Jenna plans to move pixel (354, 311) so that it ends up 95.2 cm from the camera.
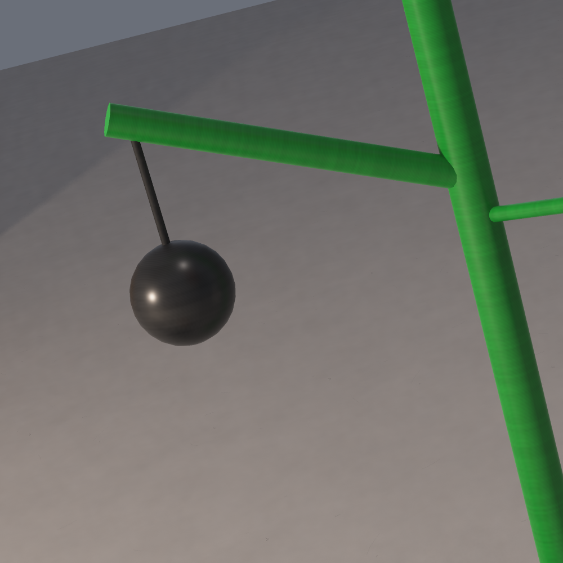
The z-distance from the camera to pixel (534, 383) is 64.2 cm.
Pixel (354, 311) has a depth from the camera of 158 cm.
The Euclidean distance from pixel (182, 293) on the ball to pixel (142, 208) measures 178.3 cm.
